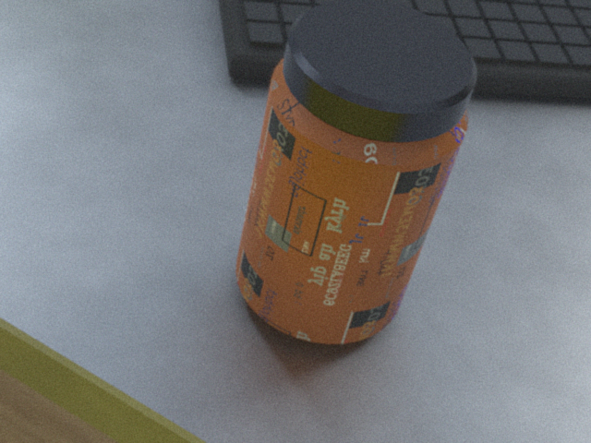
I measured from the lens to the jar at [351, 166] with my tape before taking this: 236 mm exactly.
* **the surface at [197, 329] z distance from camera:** 284 mm
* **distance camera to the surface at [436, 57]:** 243 mm
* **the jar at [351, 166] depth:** 236 mm
